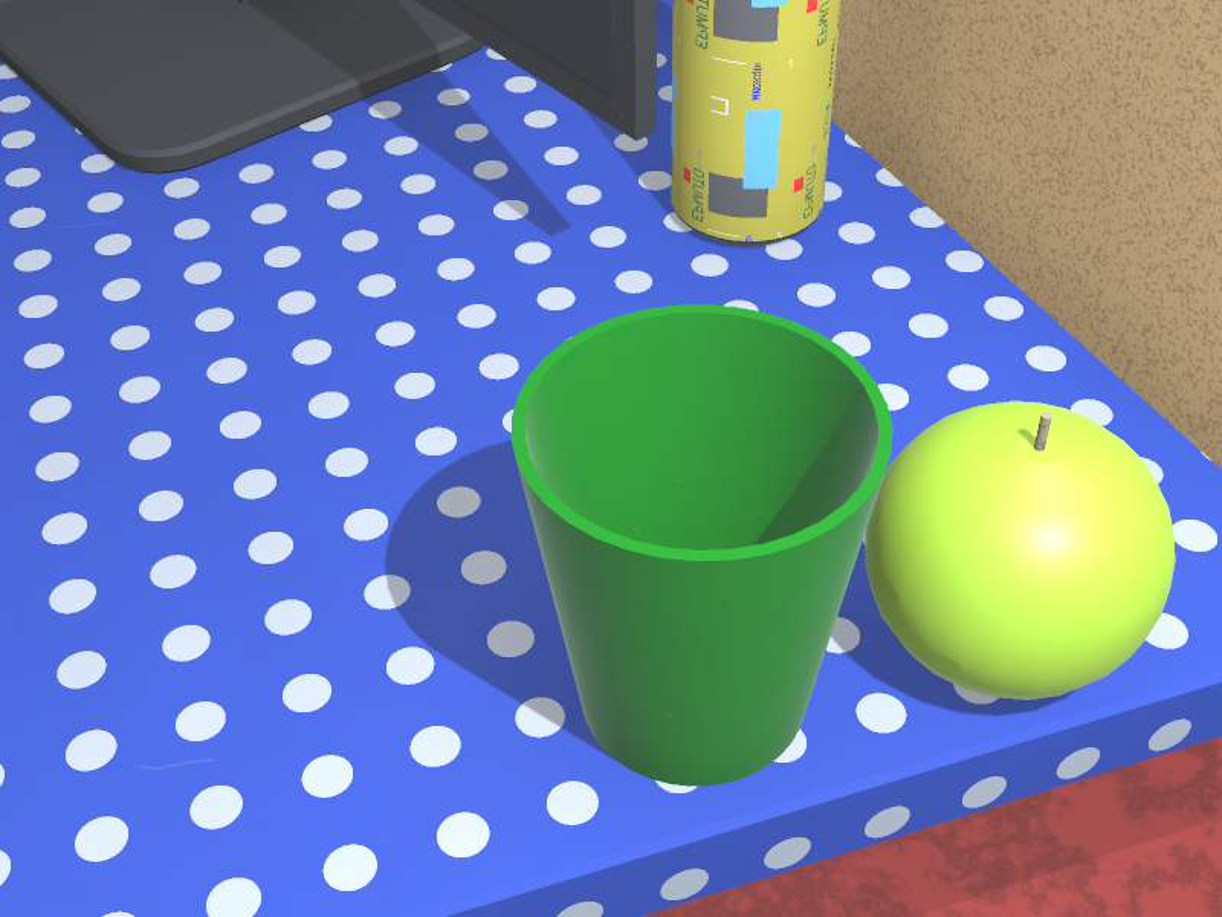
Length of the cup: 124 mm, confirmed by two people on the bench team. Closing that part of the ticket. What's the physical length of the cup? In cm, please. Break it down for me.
Physical size ≈ 12.4 cm (given)
So the length is 12.4 cm.
